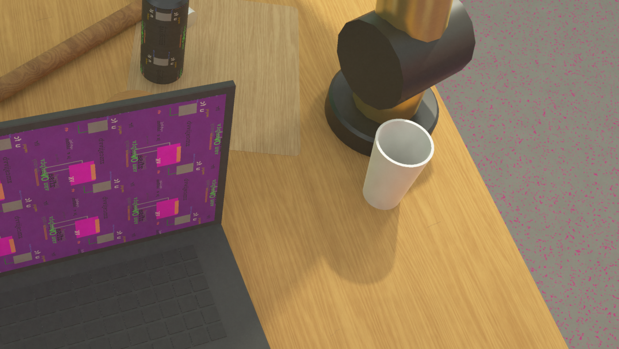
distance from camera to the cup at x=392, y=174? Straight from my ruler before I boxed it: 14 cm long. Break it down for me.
Physical size ≈ 14.0 cm (your figure)
Edge pixels: (389, 209), (409, 121)
Size in pixels = √((409 - 389)² + (209 - 121)²) = 90 px
Focal length ≈ 820 px
Distance = focal length × physical size / size in pixels = 820 × 14.0 / 90 = 127.6 cm
